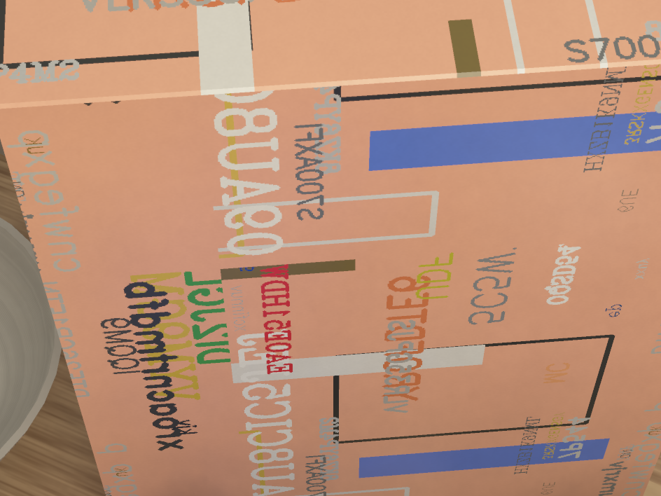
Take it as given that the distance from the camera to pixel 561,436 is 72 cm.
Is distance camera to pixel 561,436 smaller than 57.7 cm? no
